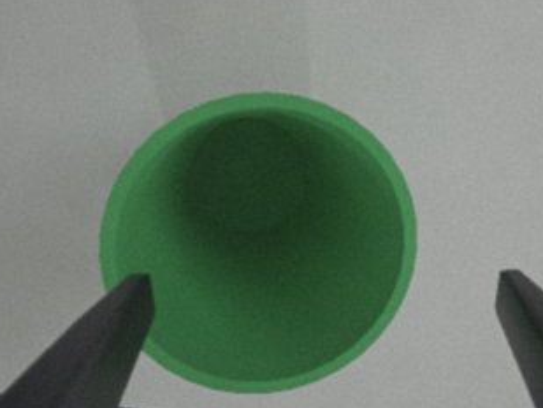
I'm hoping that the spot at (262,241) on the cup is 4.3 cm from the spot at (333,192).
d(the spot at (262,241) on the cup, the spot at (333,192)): 3.5 cm
